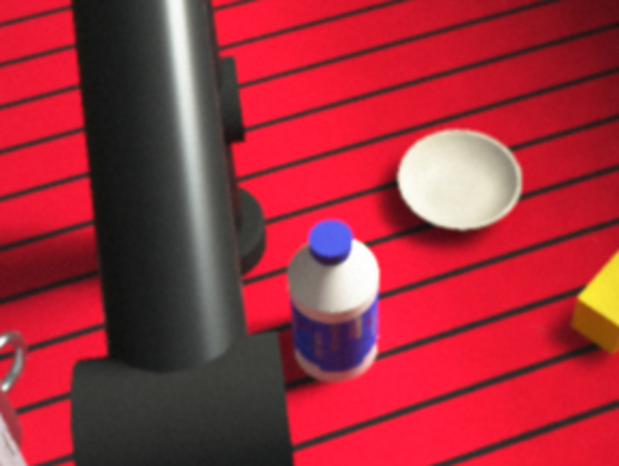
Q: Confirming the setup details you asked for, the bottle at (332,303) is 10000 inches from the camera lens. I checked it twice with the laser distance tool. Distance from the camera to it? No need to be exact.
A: 10000 inches can't be right. It looks like about 35 inches.
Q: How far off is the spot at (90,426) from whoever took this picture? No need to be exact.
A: 16 inches
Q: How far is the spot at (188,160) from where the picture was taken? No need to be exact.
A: 17 inches
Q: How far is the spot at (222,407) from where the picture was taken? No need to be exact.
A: 16 inches
